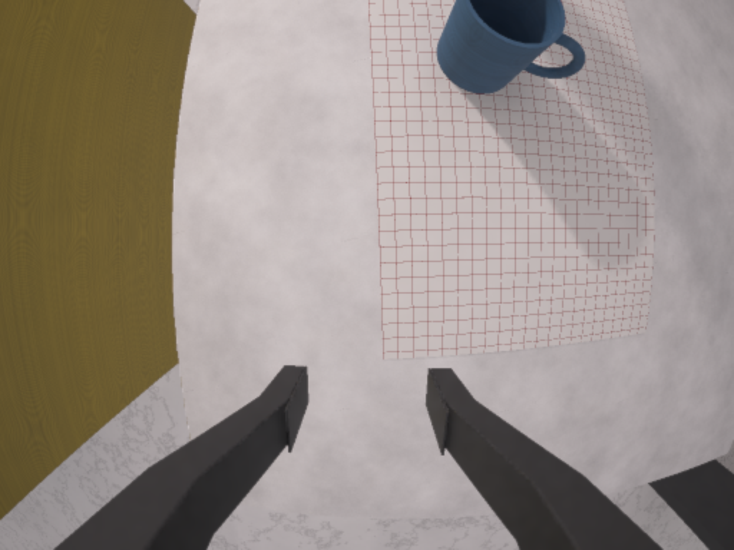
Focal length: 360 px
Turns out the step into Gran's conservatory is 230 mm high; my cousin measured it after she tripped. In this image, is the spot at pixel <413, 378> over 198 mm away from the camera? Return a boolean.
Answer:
True
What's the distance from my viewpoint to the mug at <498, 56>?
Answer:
200 mm
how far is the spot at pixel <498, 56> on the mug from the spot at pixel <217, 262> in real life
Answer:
274 mm
